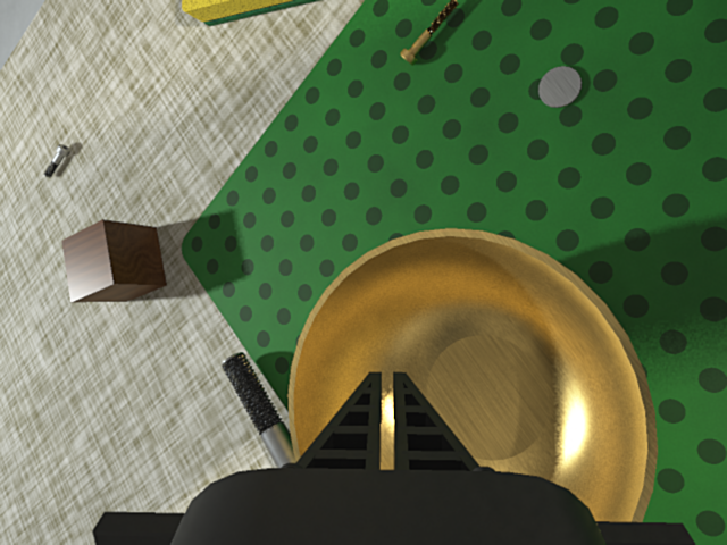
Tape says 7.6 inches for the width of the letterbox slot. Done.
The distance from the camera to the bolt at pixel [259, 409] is 12.6 inches.
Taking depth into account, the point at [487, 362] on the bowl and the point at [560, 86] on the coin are 5.3 inches apart.
